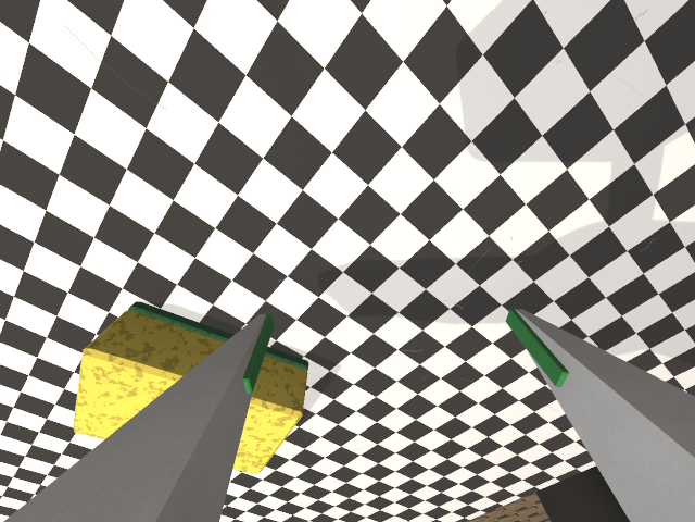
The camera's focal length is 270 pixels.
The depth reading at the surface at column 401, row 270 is 5.4 inches.
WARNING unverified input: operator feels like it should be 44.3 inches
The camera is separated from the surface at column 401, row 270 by 5.4 inches.
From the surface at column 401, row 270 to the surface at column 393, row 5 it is 4 inches.
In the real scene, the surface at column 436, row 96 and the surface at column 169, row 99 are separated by 3.9 inches, point to point.
